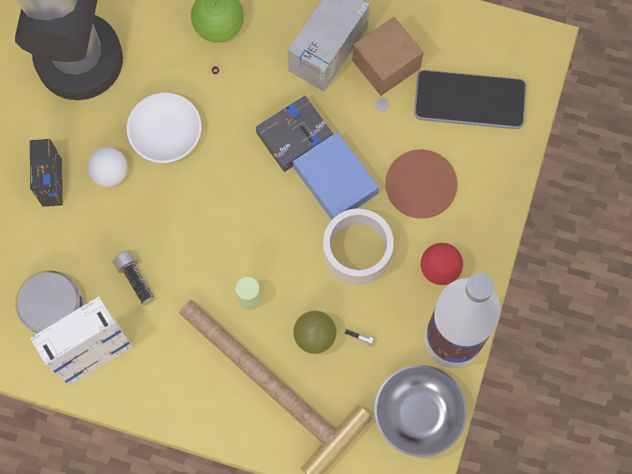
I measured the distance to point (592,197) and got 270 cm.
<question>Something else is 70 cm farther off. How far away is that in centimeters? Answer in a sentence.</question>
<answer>Going by the figure you gave, it's 340 cm.</answer>
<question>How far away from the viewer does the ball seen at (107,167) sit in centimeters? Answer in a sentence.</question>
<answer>It's 172 cm away.</answer>
